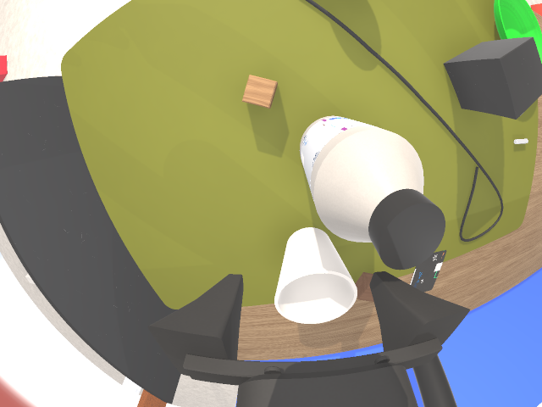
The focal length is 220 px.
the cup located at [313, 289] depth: 23.3 centimetres
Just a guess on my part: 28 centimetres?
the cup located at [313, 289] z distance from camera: 23.3 centimetres
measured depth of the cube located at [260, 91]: 16.9 centimetres
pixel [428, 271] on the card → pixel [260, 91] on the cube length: 33.4 centimetres
